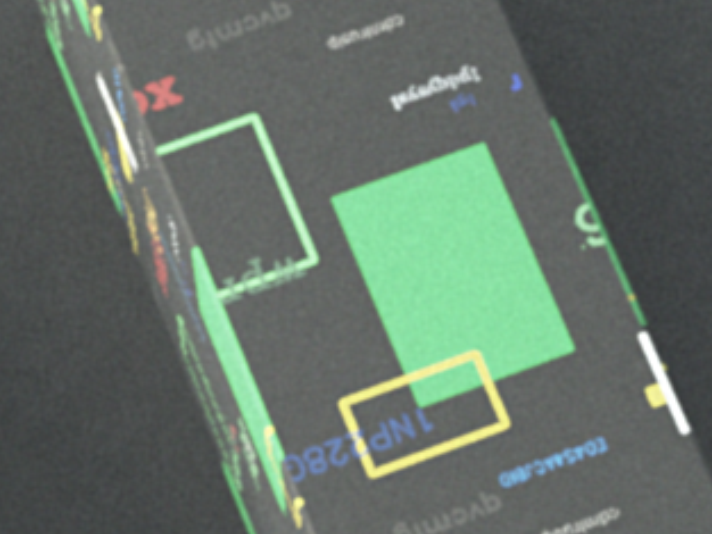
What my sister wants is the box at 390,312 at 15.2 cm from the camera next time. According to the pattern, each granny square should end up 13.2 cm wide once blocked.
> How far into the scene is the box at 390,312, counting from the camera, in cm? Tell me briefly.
Approximately 77.6 cm.
